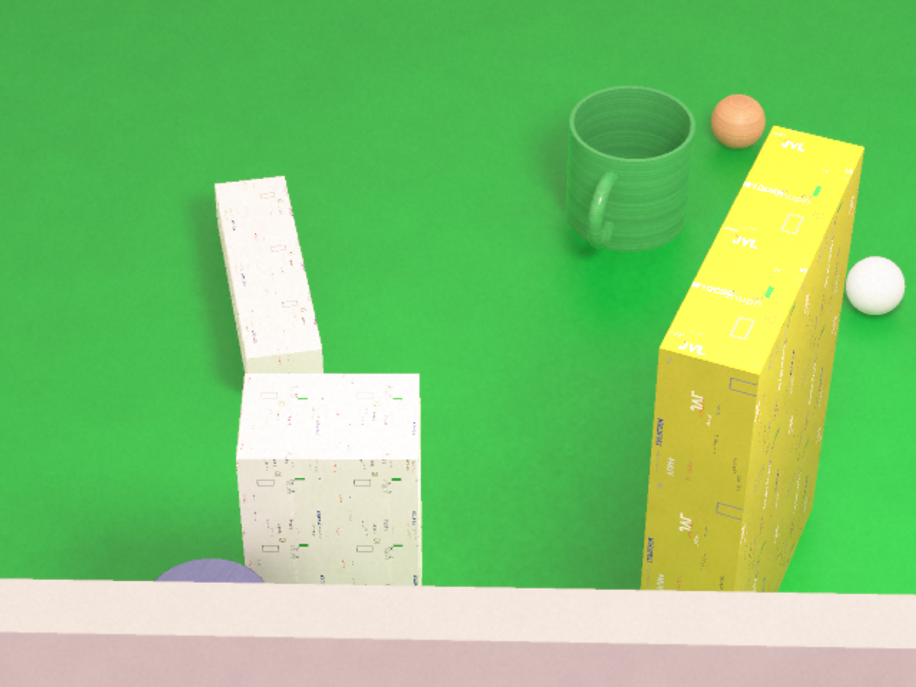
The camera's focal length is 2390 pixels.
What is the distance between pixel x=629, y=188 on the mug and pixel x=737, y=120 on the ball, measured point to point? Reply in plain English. The distance is about 14.2 centimeters.
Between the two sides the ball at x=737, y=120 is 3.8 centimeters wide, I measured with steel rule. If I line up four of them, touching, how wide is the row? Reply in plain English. That would be 15.2 centimeters.
